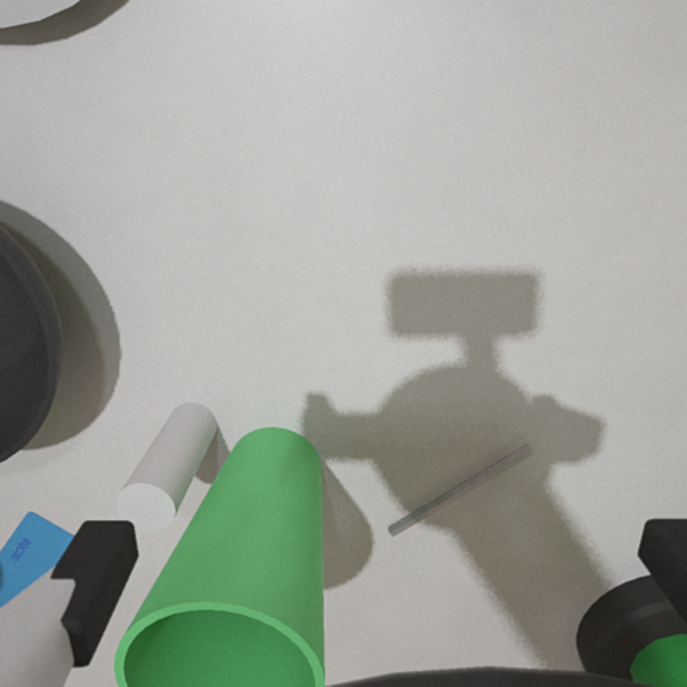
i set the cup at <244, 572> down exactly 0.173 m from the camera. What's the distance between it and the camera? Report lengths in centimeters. 17.3
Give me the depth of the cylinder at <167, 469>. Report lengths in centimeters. 21.8
